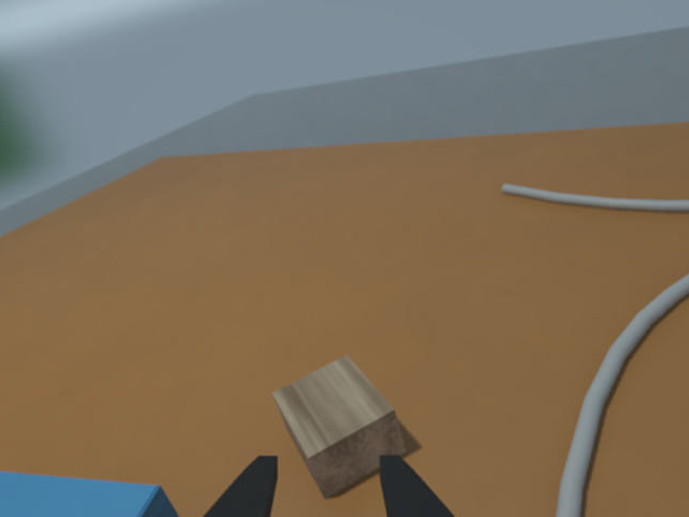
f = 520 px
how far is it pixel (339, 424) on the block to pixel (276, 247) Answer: 23.2 cm
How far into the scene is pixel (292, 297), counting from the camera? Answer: 33.4 cm
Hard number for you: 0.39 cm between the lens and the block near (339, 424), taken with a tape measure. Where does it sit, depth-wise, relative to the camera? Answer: I think there's been a mix-up: it looks like 19.5 cm, not 0.39 cm.
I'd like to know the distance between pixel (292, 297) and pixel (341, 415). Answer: 14.2 cm
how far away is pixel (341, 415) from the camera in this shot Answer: 19.9 cm
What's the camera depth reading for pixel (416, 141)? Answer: 56.2 cm
